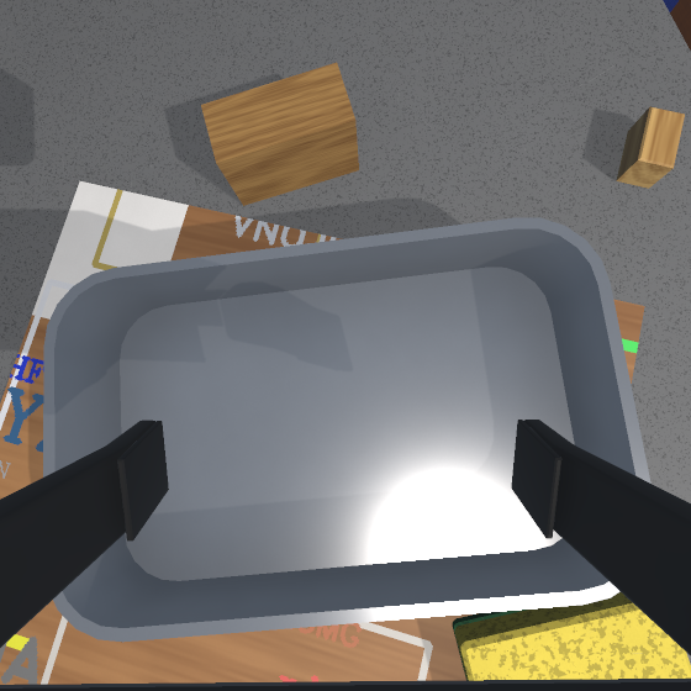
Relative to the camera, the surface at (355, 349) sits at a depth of 22.8 cm.
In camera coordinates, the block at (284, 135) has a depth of 20.7 cm.
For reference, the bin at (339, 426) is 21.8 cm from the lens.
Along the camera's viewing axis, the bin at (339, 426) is 21.8 cm out.
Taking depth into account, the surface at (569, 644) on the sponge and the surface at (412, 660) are 6.8 cm apart.
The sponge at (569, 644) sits 17.9 cm from the camera.
